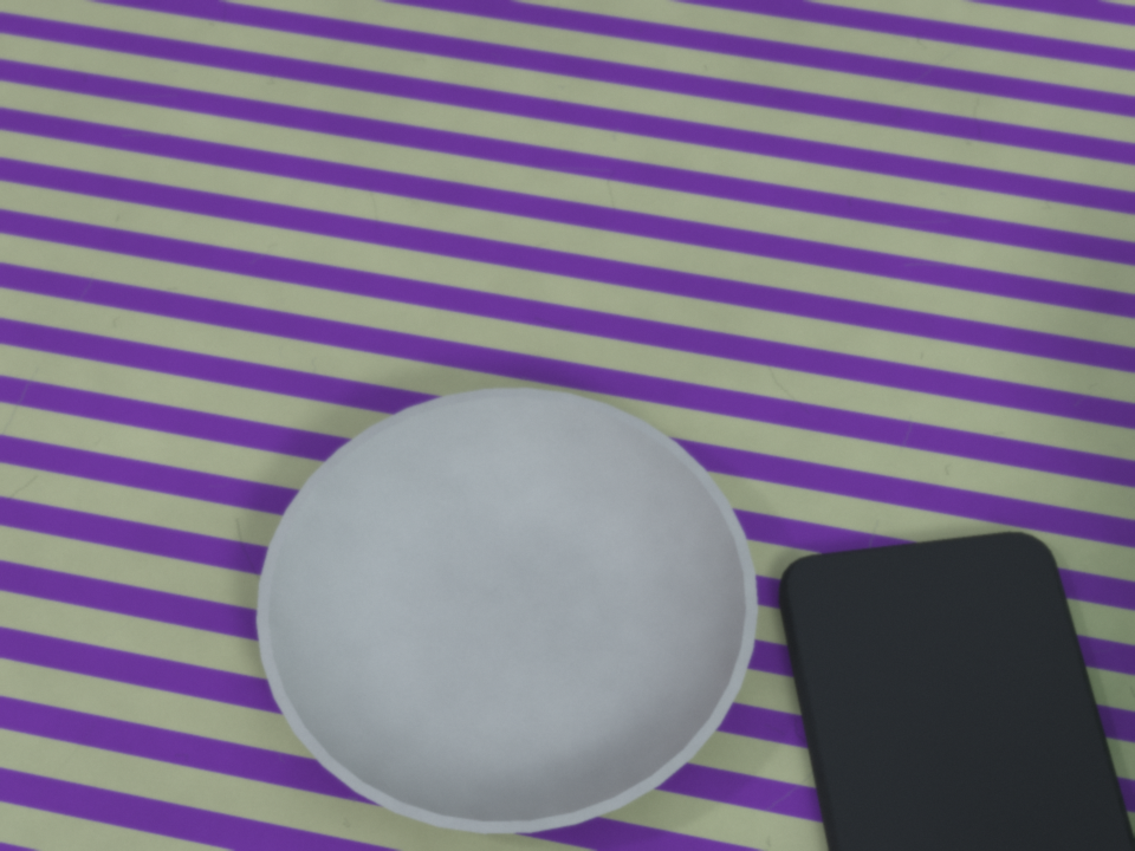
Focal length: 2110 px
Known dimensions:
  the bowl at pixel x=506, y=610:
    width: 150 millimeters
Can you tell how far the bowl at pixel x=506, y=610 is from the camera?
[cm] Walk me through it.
Physical size ~ 15.0 cm (your figure)
Edges: (258, 610), (757, 610)
Apparent size = 757 - 258 = 499 px
Distance = focal length * physical size / apparent size = 2110 * 15.0 / 499 = 63.4 cm
